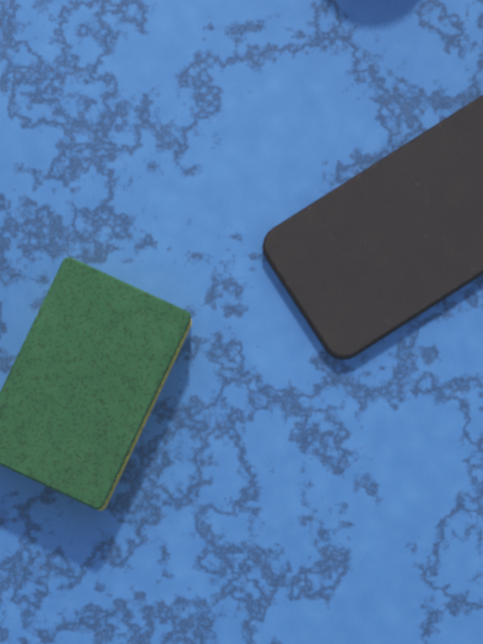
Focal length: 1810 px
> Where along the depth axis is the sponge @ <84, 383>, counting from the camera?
Somewhere near 89.5 cm.
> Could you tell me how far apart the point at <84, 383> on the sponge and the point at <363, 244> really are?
They're about 16 cm apart.
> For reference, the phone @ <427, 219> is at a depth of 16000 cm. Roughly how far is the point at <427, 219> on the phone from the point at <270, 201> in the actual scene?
The distance is about 8.1 cm.
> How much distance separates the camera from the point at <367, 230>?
92.7 cm.
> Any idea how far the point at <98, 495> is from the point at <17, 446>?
Somewhere around 4.7 cm.
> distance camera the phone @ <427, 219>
It looks closer to 92.9 cm, so I'd double-check that 16000 cm.
